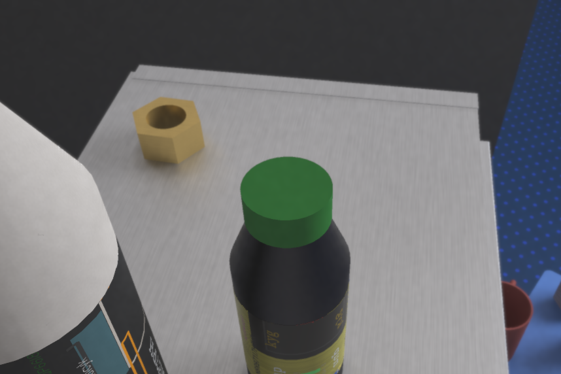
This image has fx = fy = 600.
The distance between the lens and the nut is 36 cm.
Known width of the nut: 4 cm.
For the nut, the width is 4 cm.
